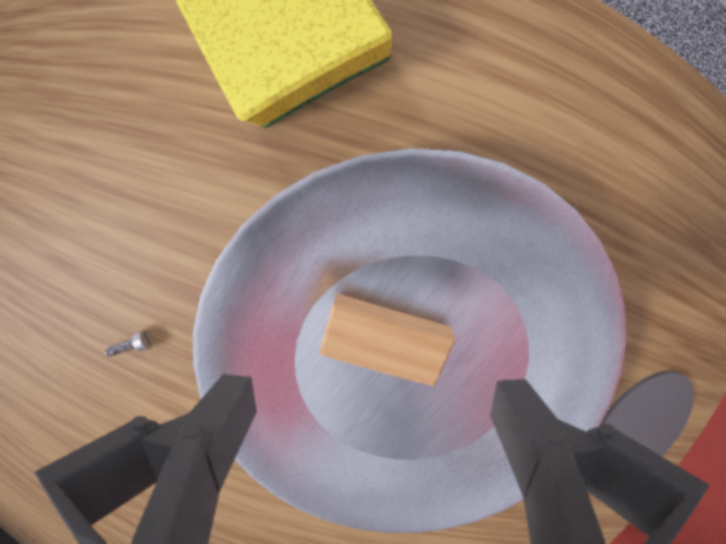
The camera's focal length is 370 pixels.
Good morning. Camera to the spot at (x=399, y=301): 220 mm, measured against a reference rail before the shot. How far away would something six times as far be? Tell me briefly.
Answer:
That would be 1320 mm.
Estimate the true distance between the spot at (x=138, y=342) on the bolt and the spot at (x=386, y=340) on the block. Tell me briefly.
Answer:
I get 174 mm.
